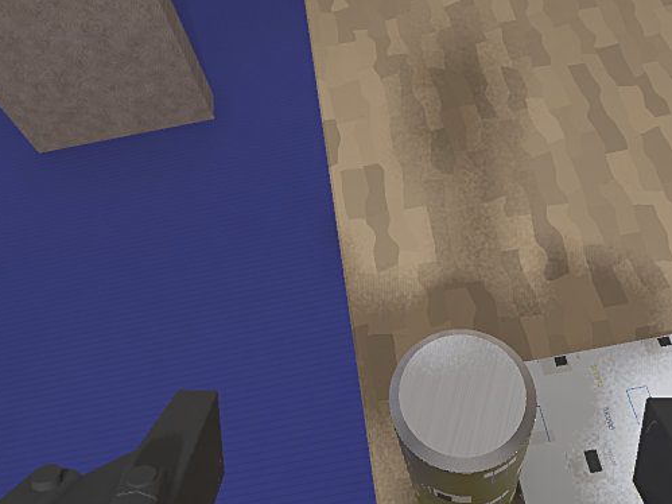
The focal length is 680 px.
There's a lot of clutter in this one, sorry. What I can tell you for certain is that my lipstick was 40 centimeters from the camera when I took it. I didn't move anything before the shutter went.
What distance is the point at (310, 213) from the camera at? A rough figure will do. 148 centimeters
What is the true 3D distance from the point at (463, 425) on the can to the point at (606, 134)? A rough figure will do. 29 centimeters
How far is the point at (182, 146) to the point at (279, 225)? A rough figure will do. 35 centimeters
